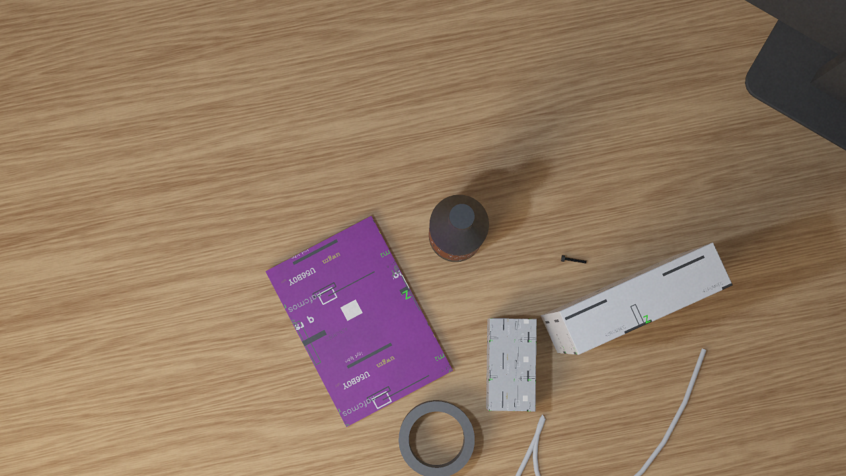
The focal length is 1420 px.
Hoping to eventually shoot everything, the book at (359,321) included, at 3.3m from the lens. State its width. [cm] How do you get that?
Depth ≈ 196.6 cm
Opposite edges: (306, 349), (412, 293)
Apparent size = √((412 − 306)² + (349 − 293)²) = 120 px
True size = depth × apparent size / focal length = 196.6 × 120 / 1420 = 16.6 cm
